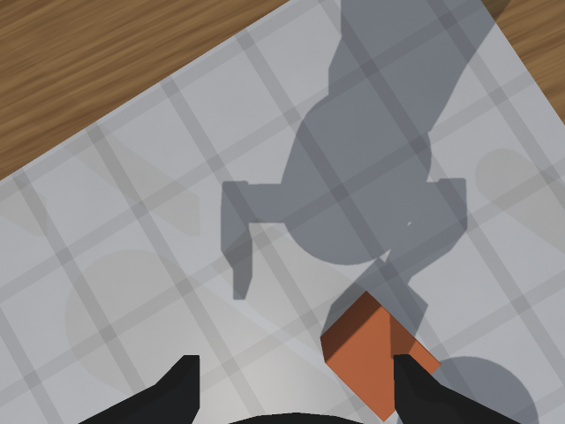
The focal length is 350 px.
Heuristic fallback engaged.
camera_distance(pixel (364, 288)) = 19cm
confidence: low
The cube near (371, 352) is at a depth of 17.8cm.
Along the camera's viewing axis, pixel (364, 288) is 22.1cm out.
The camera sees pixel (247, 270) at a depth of 22.4cm.
